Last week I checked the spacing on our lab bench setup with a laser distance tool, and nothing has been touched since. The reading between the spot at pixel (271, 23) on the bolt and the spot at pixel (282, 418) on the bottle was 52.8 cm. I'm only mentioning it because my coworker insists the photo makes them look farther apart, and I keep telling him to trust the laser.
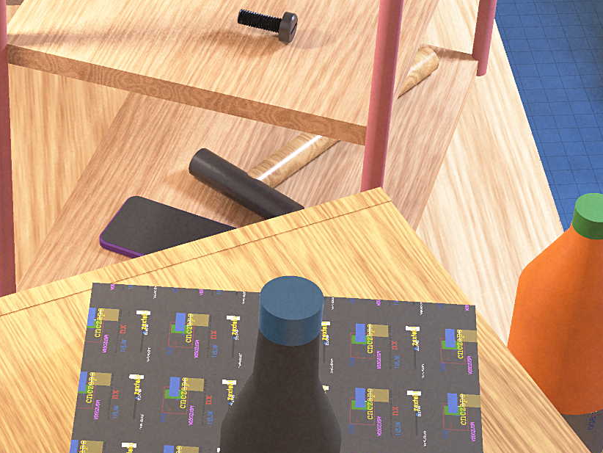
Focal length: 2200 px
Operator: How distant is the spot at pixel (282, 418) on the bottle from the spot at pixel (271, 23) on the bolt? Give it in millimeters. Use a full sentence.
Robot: Going straight from the spot at pixel (271, 23) on the bolt to the spot at pixel (282, 418) on the bottle covers 528 millimetres.
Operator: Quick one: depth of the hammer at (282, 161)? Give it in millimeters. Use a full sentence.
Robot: The hammer at (282, 161) sits 1603 millimetres from the camera.
